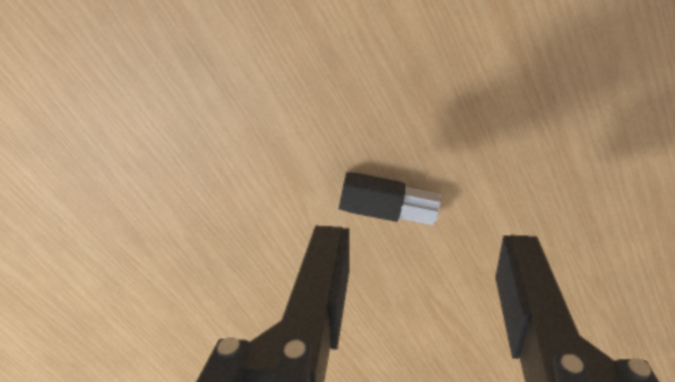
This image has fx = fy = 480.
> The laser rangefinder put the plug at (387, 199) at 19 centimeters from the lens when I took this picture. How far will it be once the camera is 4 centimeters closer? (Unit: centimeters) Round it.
15
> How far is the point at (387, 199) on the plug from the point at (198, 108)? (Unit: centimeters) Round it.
8
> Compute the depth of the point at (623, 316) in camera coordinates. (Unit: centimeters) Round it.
22
